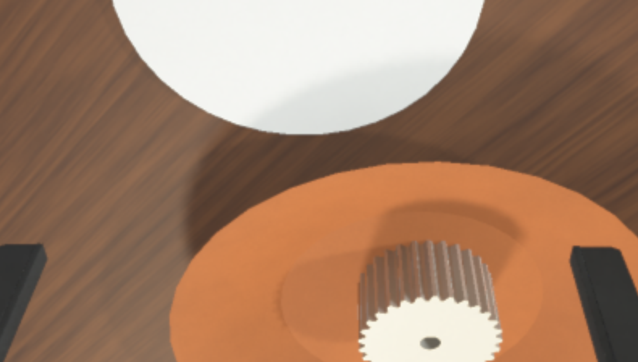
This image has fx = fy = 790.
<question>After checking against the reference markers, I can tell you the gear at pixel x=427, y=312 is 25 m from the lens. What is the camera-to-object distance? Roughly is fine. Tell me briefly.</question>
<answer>That 25 m doesn't fit this picture. I'd estimate 25 cm.</answer>
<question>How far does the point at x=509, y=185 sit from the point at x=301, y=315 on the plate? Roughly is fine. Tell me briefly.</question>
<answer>10 cm or so.</answer>
